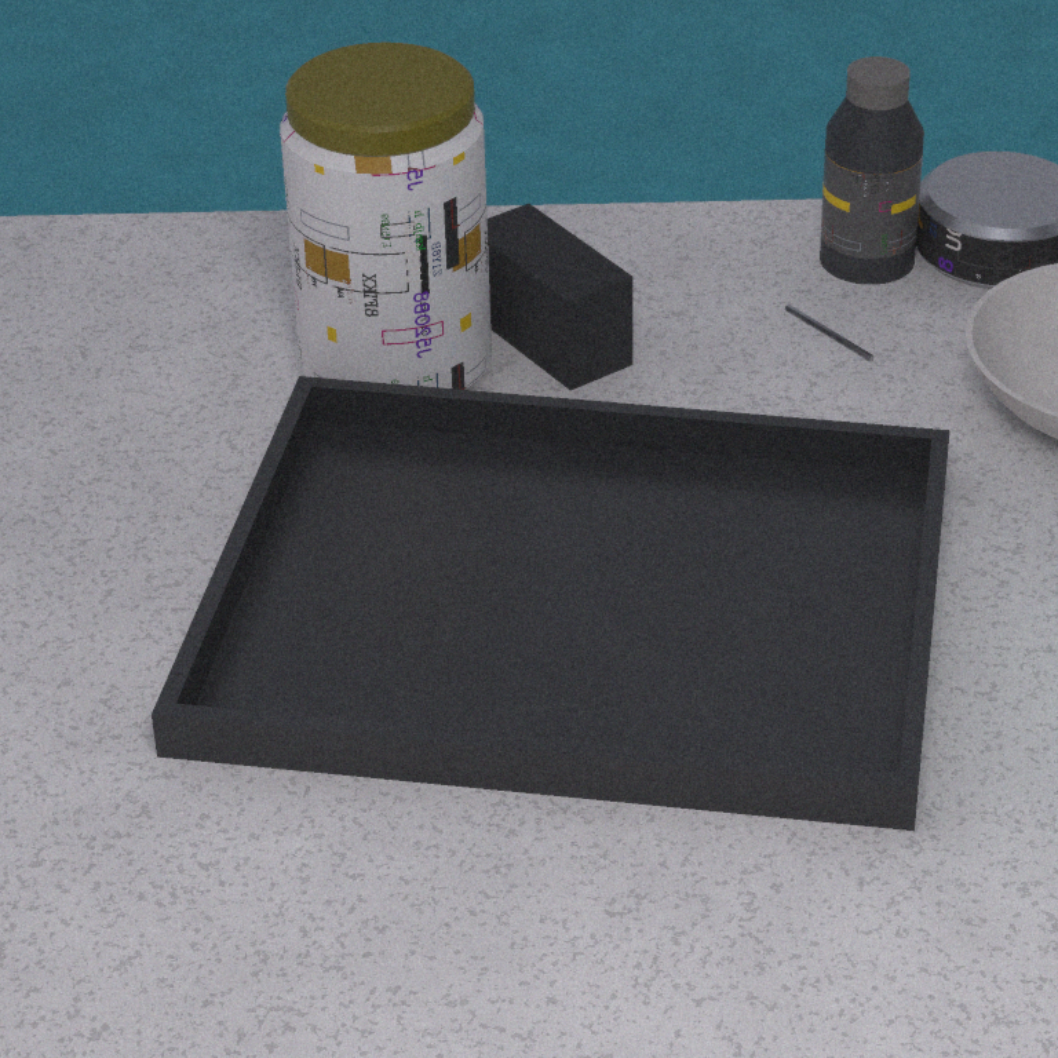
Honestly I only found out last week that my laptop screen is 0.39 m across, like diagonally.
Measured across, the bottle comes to 0.05 m.
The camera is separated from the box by 1.24 m.
